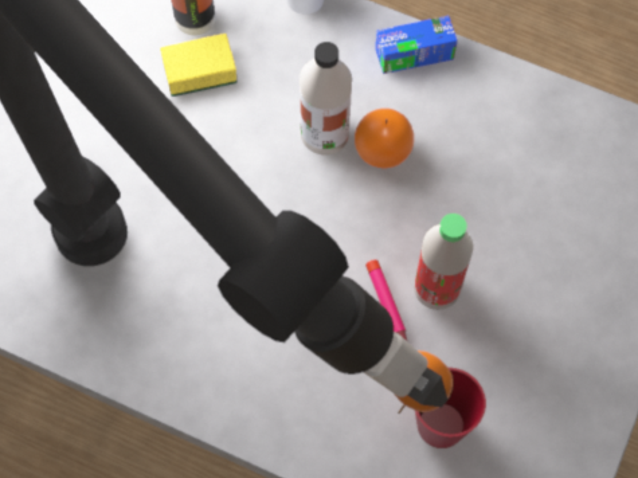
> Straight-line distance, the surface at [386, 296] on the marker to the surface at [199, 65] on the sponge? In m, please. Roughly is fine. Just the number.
0.4
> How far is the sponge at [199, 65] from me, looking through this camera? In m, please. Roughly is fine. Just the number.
1.5
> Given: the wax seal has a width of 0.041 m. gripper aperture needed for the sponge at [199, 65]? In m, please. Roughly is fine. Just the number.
0.1
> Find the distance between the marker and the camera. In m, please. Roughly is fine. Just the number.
1.4
